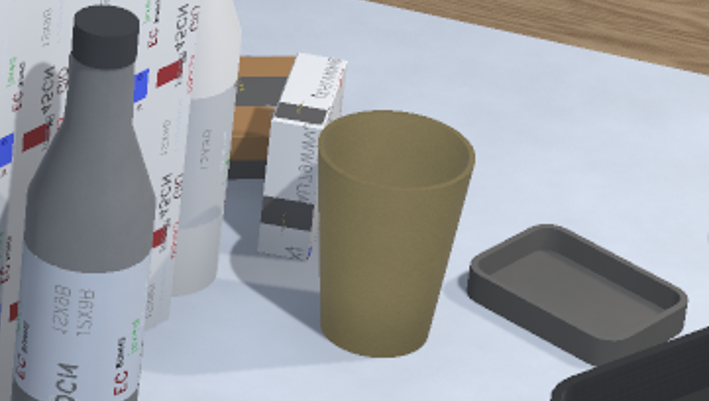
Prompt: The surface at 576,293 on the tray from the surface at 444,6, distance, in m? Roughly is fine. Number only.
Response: 0.5

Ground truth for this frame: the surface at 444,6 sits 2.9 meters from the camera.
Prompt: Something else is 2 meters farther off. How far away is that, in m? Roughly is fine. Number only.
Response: 4.9

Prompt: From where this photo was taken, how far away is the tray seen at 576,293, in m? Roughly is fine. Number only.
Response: 2.4

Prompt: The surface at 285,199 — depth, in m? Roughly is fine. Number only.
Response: 2.4

